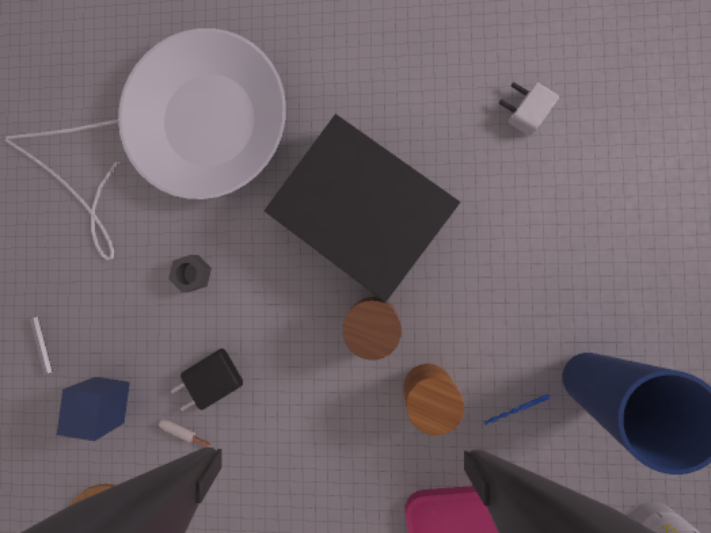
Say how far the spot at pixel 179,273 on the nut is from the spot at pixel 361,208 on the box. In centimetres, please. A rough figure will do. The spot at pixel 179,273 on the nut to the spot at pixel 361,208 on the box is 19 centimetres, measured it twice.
19 centimetres

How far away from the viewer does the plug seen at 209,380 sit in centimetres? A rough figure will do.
~39 centimetres

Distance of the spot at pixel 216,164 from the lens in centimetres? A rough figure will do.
~40 centimetres

